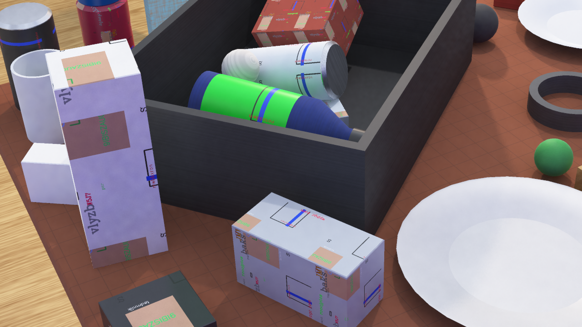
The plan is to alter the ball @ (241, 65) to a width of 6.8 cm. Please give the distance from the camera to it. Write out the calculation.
Actual span ≈ 4.1 cm
Edges: (223, 59), (259, 68)
Apparent span = √((259 − 223)² + (68 − 59)²) = 37 px
Focal length ≈ 930 px
Distance from the camera = focal length × actual span / apparent span = 930 × 4.1 / 37 = 103.1 cm
